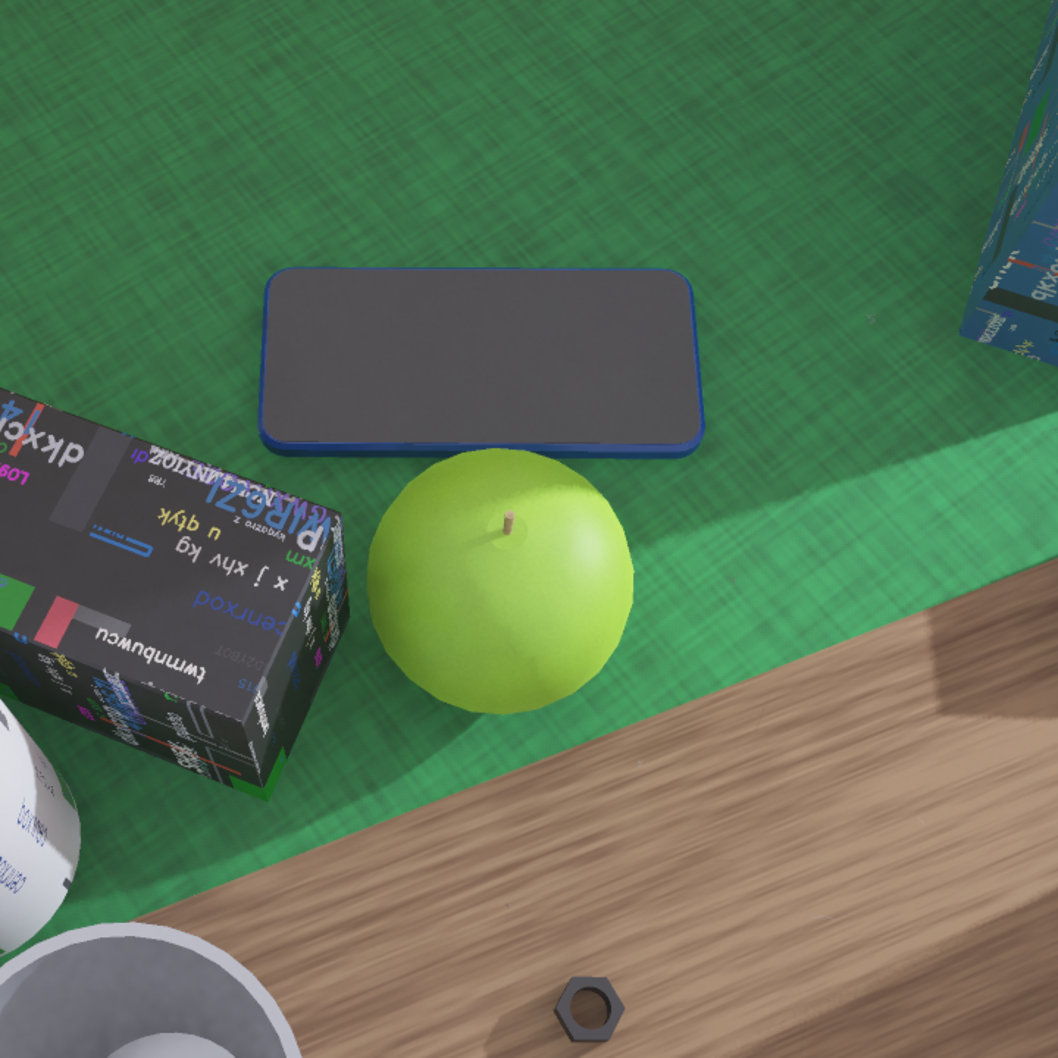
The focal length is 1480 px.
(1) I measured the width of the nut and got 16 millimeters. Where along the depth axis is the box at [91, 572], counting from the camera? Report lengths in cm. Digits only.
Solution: 36.7
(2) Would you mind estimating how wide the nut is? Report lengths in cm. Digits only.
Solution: 1.6
